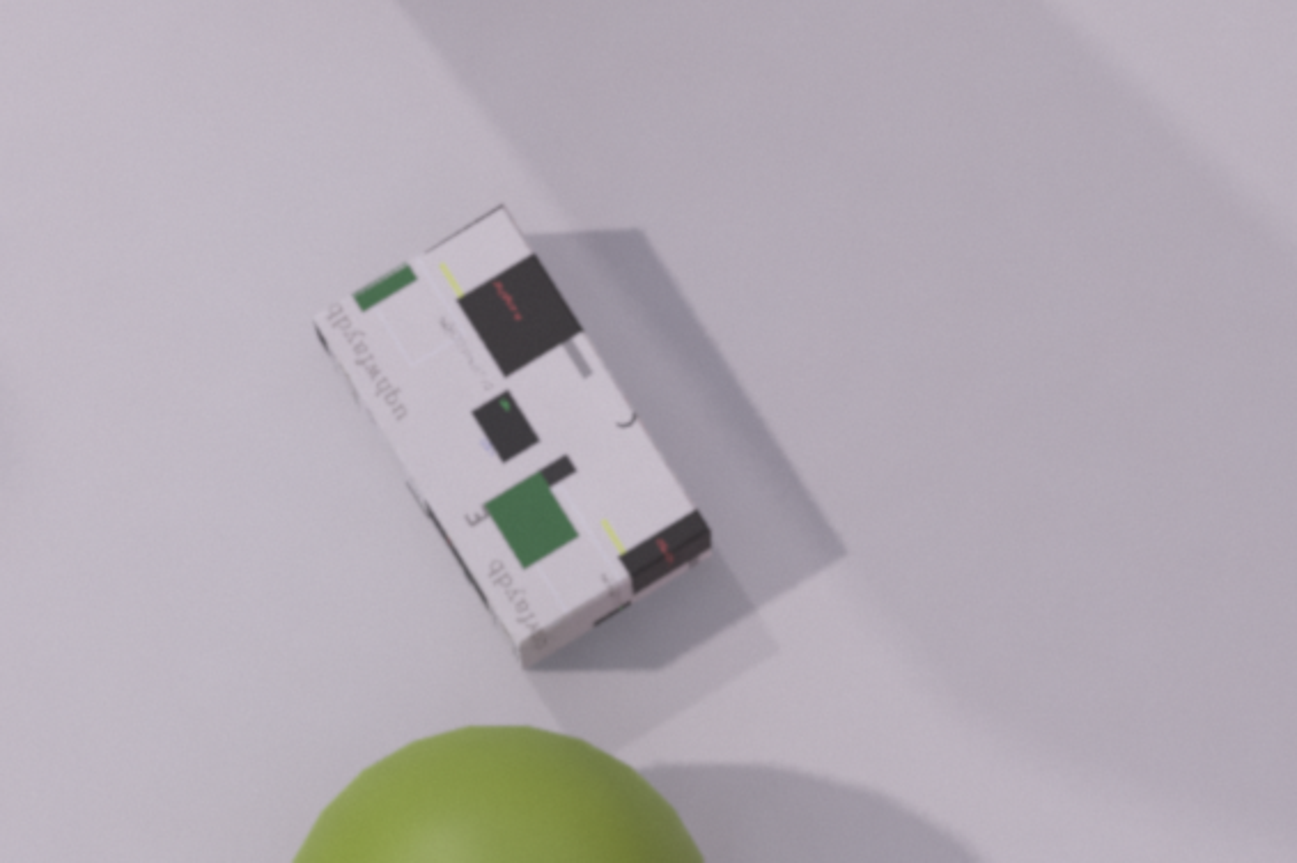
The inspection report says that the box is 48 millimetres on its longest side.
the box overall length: 48 millimetres.
